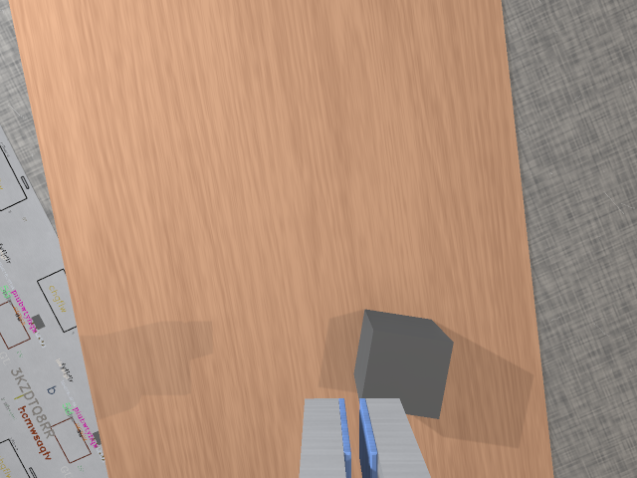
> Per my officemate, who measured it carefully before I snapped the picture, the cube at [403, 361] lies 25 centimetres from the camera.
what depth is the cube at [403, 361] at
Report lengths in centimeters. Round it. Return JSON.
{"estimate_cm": 25}
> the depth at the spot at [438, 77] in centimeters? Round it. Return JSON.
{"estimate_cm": 28}
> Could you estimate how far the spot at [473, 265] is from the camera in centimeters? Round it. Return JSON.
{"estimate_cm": 29}
